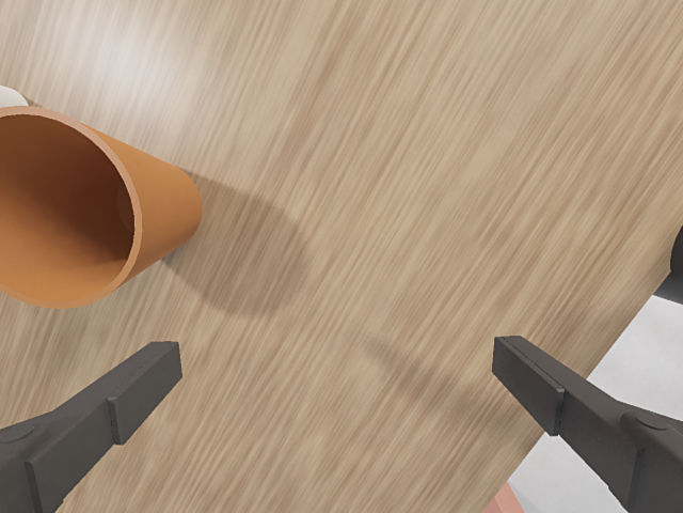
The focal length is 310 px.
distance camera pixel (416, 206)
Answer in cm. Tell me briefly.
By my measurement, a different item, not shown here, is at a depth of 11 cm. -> Close to 20 cm.
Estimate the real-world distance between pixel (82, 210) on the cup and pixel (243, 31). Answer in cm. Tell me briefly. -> Straight line: 14 cm.
